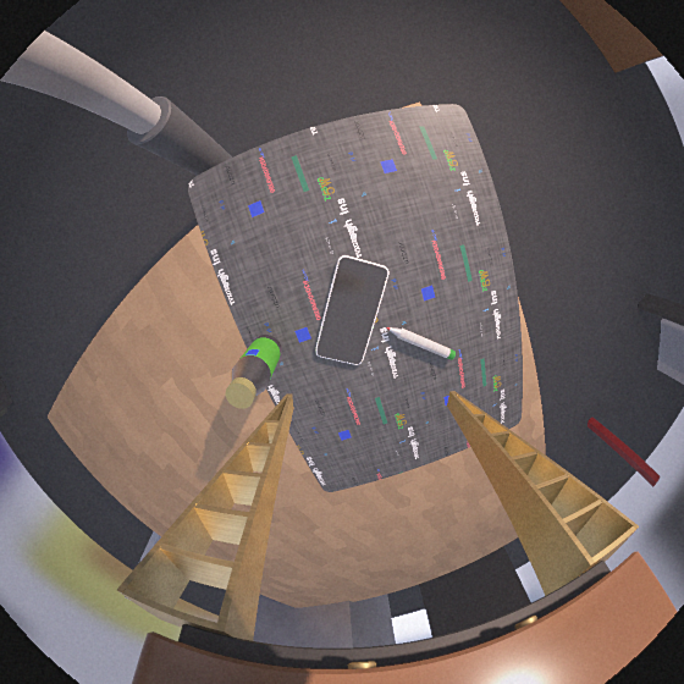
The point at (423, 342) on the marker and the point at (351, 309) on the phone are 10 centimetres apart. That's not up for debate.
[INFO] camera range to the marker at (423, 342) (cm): 33
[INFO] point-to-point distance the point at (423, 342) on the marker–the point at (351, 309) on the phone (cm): 10
